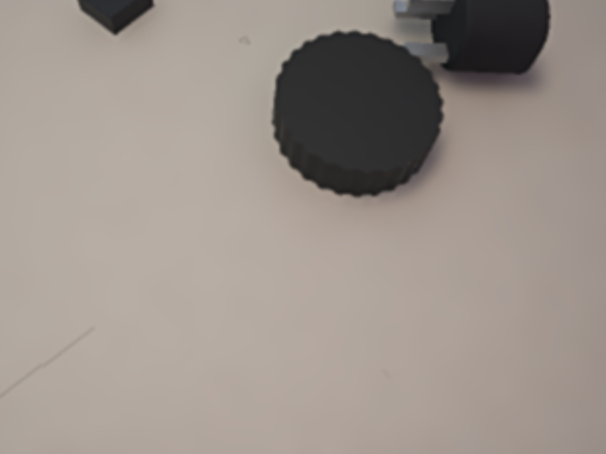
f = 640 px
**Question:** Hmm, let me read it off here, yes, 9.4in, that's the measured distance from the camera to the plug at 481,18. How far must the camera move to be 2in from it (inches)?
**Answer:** 7.4in.

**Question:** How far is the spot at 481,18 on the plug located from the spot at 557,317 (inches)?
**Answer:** 4.8in.

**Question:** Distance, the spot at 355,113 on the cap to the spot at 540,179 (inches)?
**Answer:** 3.5in.

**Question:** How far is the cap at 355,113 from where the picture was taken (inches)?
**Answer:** 9.4in.

